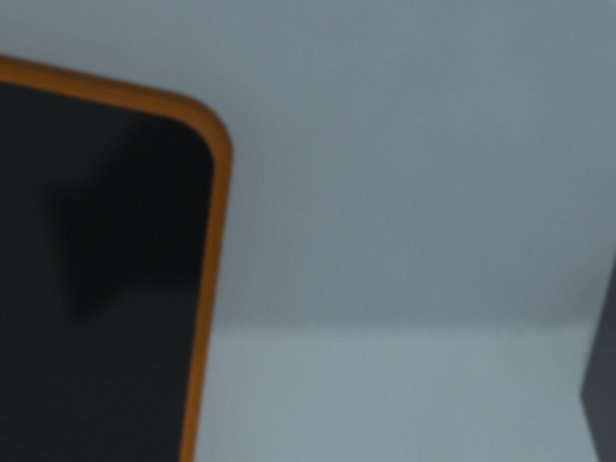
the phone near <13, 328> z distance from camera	17 centimetres
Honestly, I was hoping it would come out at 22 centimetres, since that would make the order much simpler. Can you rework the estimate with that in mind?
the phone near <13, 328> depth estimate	17 centimetres
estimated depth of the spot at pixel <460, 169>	15 centimetres
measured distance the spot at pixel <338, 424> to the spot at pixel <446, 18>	9 centimetres
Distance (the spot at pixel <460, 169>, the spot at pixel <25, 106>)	7 centimetres
